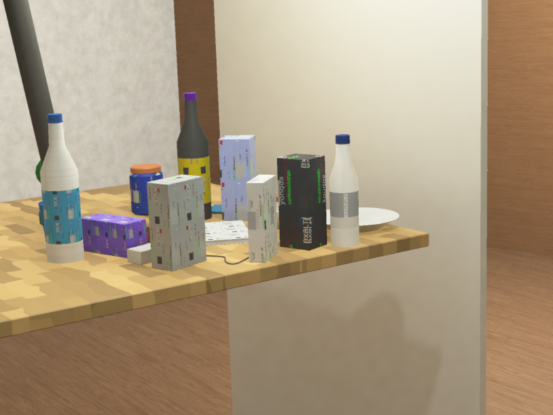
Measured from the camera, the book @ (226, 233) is 7.7 ft away.
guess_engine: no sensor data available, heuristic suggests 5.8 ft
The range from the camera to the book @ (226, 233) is 7.7 ft.
